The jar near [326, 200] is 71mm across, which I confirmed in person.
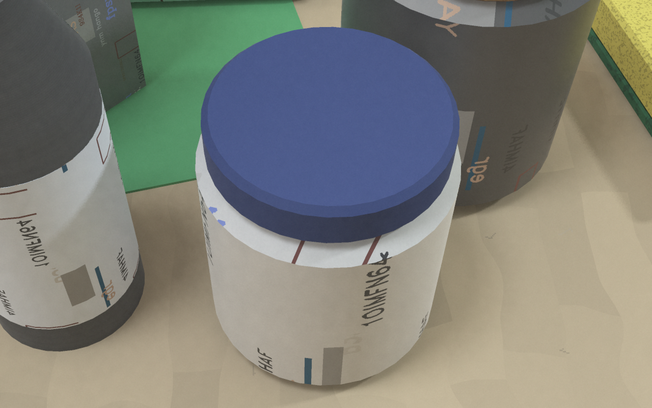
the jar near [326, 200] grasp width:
71mm
